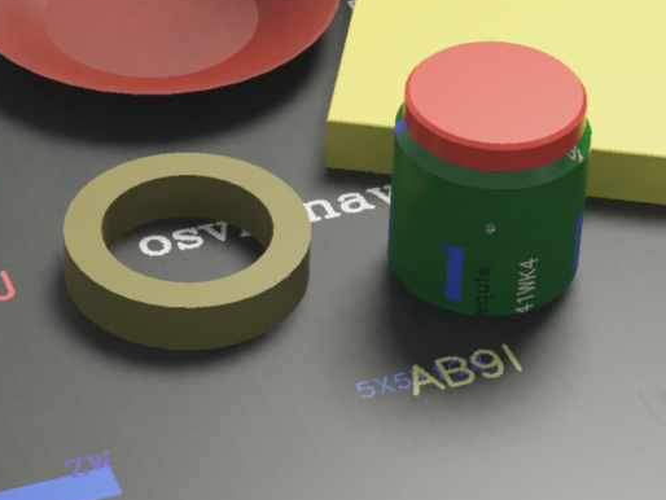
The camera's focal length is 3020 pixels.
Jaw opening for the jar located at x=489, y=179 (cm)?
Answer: roughly 8cm
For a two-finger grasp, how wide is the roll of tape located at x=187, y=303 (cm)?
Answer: It measures about 11cm.
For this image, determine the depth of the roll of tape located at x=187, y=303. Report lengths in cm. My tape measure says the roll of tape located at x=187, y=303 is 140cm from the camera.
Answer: The camera is 140cm from the roll of tape located at x=187, y=303.
